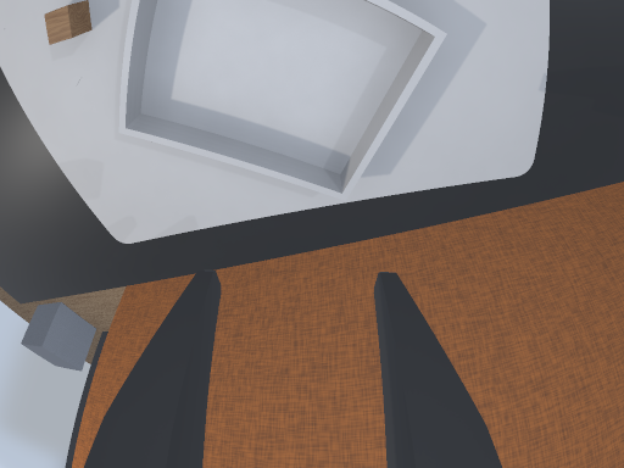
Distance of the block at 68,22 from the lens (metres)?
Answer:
about 0.124 m
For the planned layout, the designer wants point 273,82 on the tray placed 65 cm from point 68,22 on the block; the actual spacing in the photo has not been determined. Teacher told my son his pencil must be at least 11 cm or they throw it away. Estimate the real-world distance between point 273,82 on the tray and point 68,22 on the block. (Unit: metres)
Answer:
about 0.16 m
